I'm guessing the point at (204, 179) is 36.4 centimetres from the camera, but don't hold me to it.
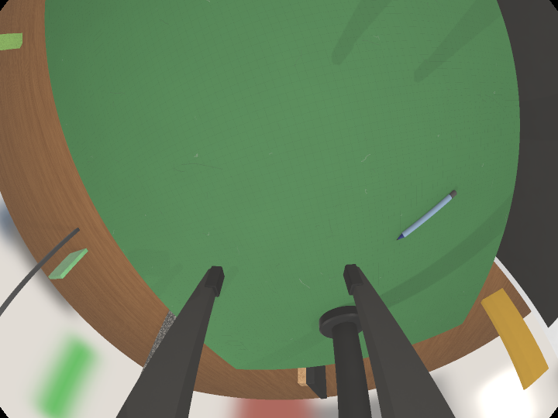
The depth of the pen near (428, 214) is 22.7 centimetres.
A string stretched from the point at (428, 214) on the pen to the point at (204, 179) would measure 27.9 centimetres.
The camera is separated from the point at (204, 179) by 23.1 centimetres.
